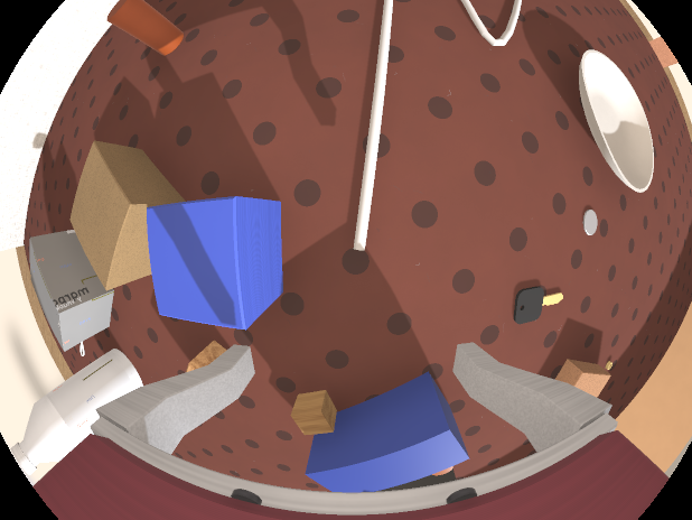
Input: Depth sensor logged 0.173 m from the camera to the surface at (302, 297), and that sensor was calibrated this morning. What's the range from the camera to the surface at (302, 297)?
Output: 0.173 m.
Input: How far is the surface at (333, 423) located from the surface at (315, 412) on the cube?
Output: 0.025 m.
